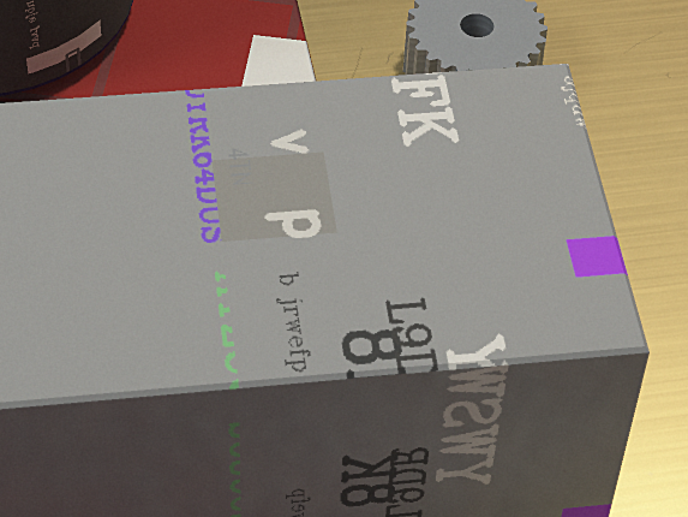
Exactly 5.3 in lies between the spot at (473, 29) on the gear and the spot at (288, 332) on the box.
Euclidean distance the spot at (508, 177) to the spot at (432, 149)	0.5 in
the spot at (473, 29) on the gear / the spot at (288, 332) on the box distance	5.3 in
